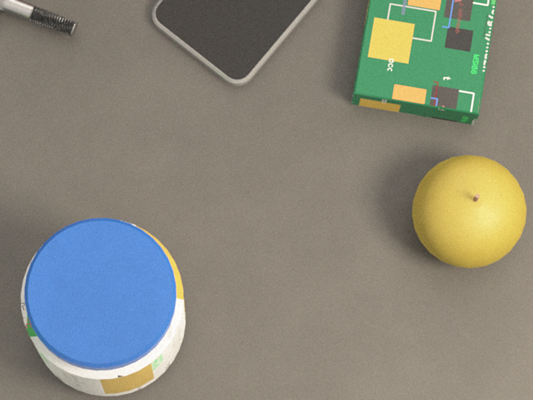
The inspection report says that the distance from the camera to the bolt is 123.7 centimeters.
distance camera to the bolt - 123.7 centimeters
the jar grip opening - 8.8 centimeters
